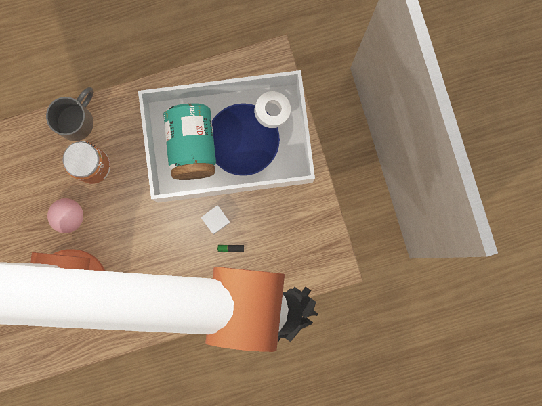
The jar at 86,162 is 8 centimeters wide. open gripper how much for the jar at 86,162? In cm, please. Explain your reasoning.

Physical size ≈ 8.0 cm (your figure)
There's nothing to calculate: the width is 8.0 cm.
